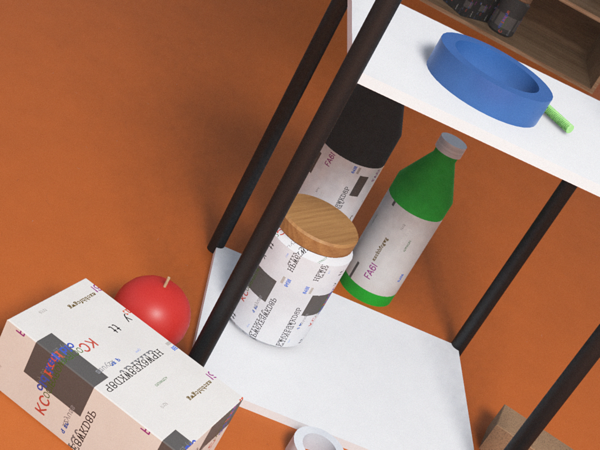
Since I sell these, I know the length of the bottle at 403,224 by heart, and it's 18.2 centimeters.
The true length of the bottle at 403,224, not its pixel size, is 18.2 centimeters.
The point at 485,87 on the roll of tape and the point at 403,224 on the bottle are 28.2 centimeters apart.
